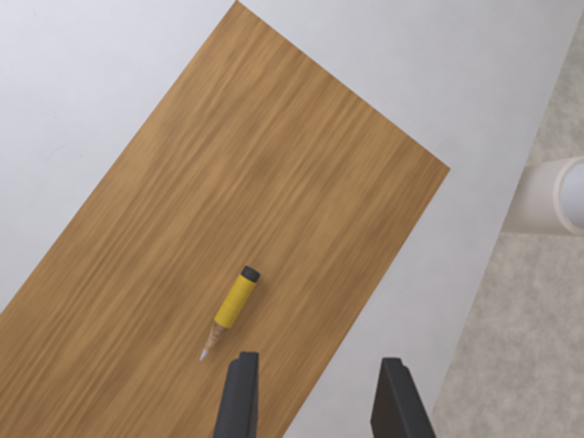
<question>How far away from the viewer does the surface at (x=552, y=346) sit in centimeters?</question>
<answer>138 cm</answer>
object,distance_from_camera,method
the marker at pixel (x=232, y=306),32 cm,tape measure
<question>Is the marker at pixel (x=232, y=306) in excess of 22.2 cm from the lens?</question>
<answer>Yes</answer>
